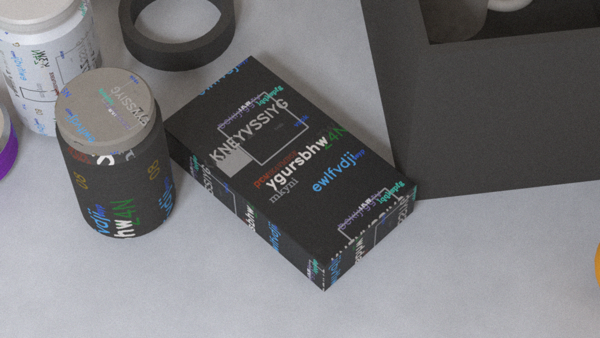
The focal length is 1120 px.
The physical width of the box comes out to 10cm.
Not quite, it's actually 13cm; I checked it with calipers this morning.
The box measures 13cm across.
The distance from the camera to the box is 104cm.
